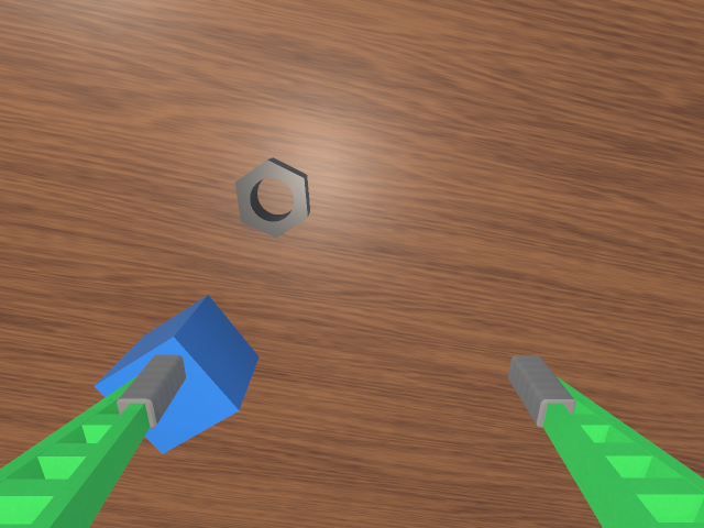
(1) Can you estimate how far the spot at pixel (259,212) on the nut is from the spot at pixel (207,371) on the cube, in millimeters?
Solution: 62 millimetres.
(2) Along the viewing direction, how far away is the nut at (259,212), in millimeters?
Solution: 152 millimetres.
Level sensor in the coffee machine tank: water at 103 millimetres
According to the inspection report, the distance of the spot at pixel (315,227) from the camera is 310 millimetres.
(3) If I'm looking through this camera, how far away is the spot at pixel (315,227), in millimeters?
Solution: 310 millimetres.
